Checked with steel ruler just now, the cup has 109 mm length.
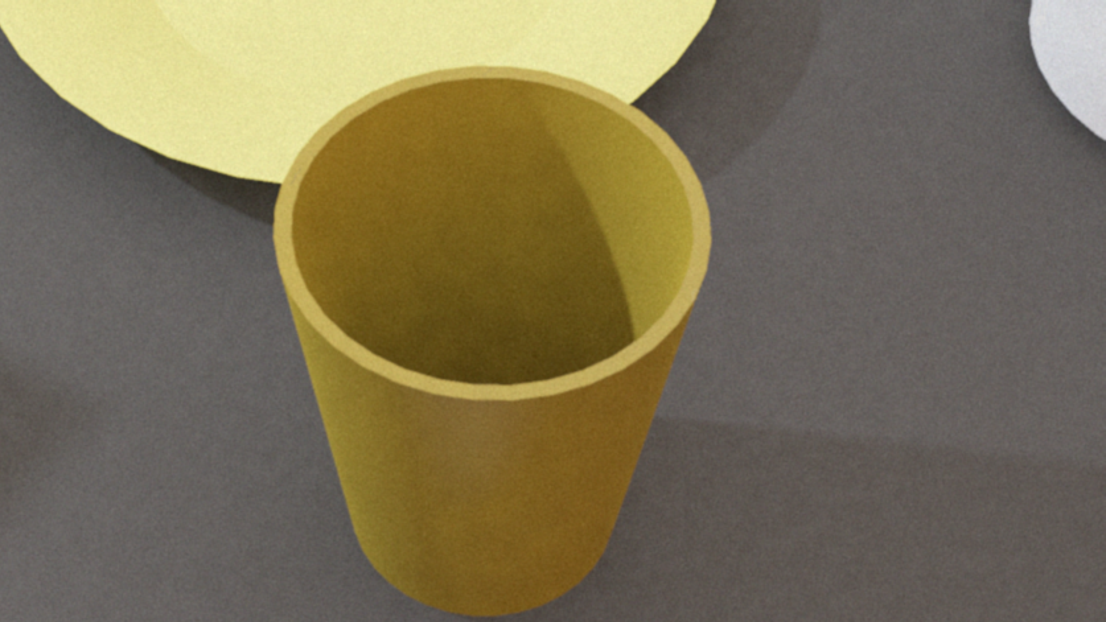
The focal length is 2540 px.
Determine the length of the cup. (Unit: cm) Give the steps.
Real span = 10.9 cm (given)
There's nothing to calculate: the length is 10.9 cm.
